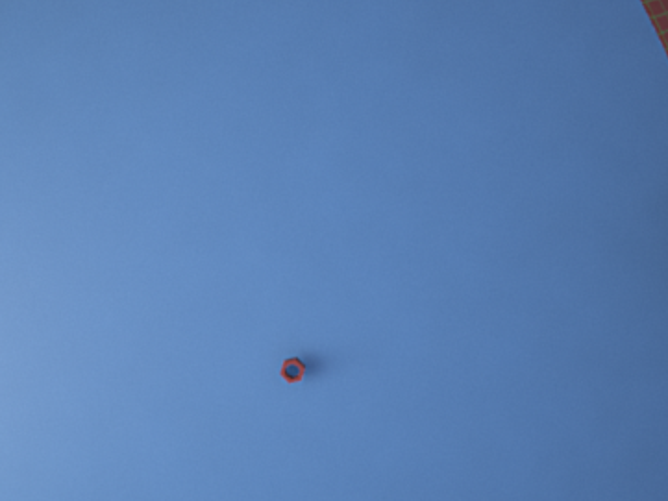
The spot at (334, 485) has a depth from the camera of 43 cm.
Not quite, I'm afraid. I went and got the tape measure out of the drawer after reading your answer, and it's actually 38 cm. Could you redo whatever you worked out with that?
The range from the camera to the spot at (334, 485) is 38 cm.
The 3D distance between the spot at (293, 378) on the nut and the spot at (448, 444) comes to 11 cm.
